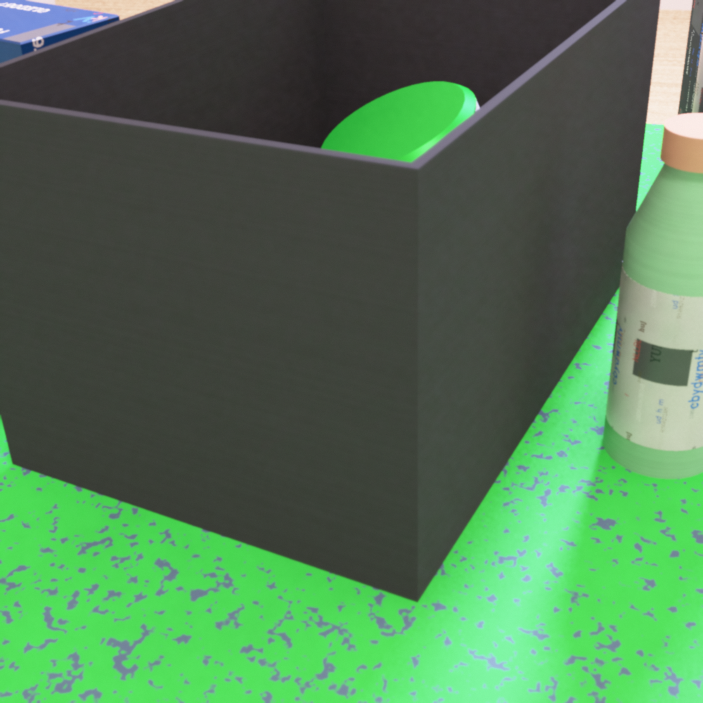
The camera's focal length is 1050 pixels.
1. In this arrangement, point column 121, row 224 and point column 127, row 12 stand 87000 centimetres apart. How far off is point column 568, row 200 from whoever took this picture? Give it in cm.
~45.7 centimetres
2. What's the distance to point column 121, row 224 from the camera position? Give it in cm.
~36.7 centimetres
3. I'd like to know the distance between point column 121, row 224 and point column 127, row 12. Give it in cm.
87000 centimetres can't be right. It looks like about 511.2 centimetres.
